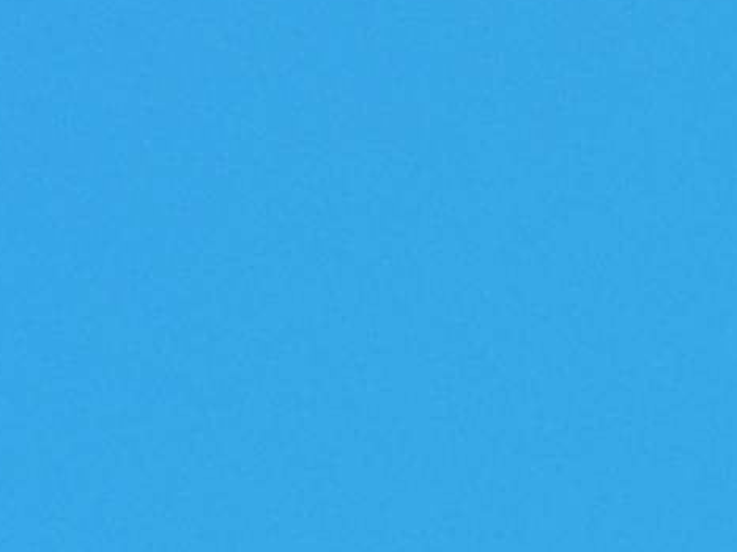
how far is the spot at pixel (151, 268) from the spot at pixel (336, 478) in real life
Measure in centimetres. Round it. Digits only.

3

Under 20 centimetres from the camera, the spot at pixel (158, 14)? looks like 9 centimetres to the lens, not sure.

No.

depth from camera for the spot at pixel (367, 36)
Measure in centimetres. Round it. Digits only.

57

